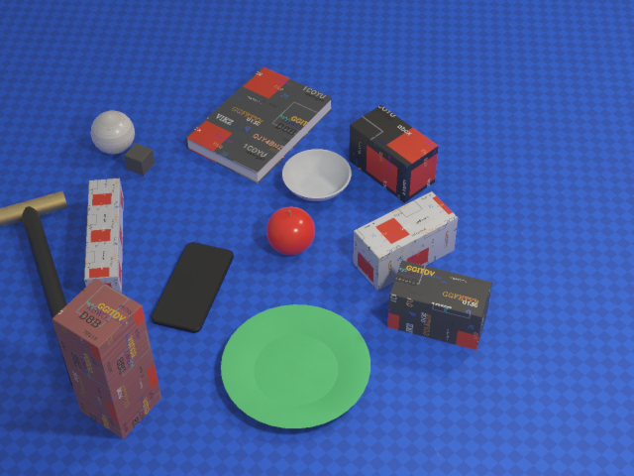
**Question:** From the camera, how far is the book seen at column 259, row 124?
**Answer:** It's roughly 1.74 m from the lens.

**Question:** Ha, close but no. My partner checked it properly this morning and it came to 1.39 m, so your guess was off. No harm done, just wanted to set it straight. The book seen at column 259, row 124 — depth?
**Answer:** 1.39 m.

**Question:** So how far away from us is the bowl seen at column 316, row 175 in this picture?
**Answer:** 1.35 m from the camera.

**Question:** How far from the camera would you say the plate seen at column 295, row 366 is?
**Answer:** 1.17 m from the camera.

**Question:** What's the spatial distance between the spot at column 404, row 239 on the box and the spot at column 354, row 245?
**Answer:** Straight line: 0.06 m.

